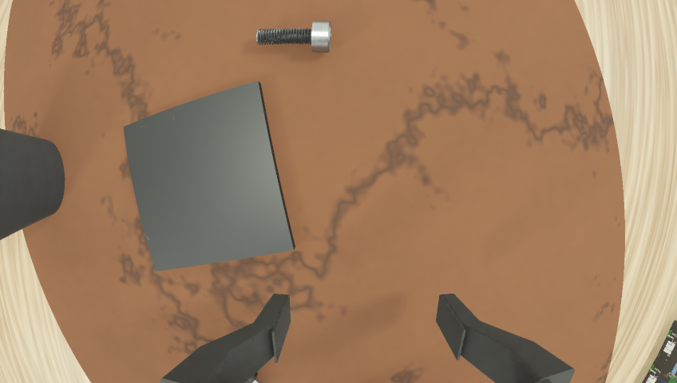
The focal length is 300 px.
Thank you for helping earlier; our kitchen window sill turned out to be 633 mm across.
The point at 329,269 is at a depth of 144 mm.
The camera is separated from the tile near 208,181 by 134 mm.
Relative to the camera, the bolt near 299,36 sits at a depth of 122 mm.
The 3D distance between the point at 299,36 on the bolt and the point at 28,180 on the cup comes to 169 mm.
